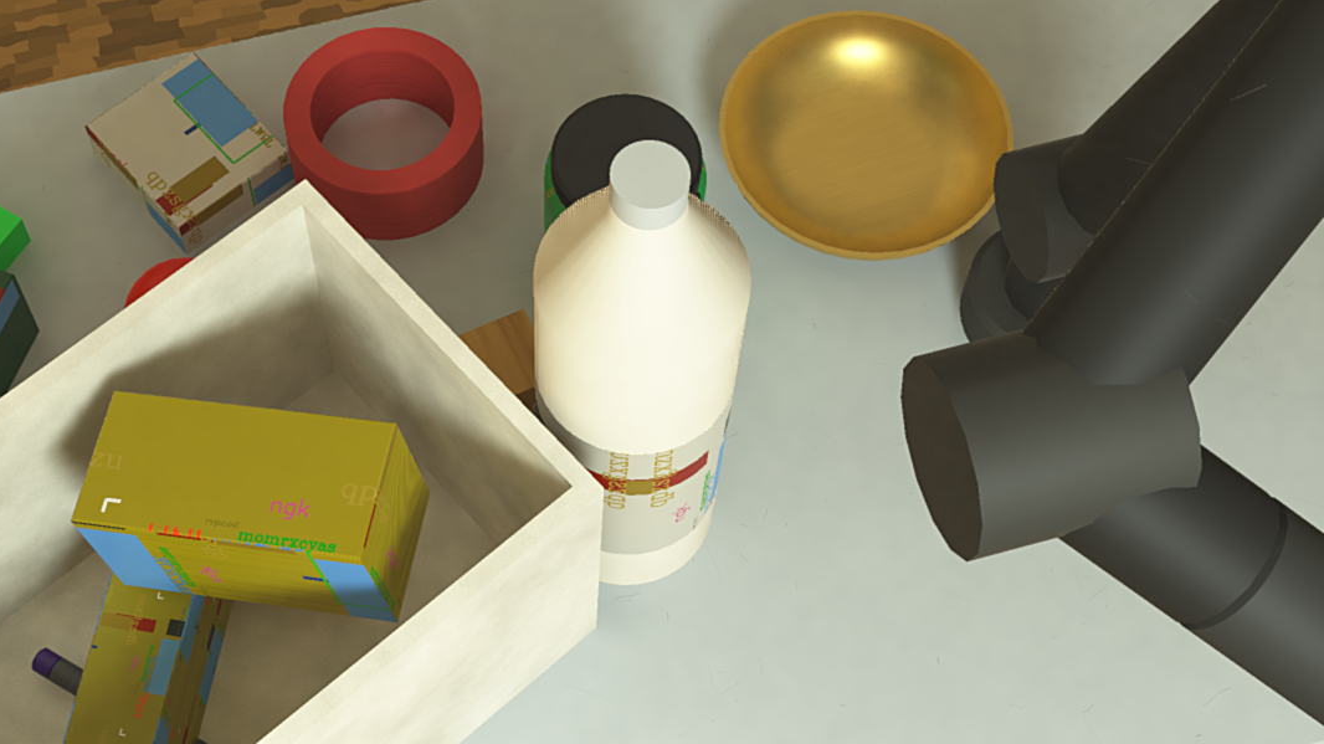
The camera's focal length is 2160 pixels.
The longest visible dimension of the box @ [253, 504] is 145 mm.
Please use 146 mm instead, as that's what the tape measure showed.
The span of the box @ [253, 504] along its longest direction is 146 mm.
